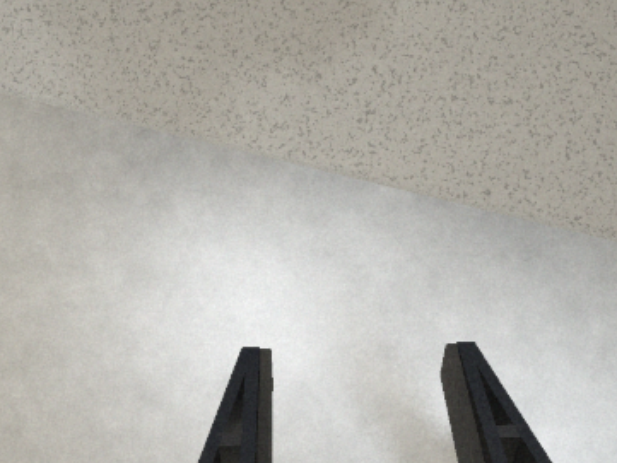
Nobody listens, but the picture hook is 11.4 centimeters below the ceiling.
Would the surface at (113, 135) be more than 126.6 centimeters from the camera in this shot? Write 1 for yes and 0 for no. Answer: 0
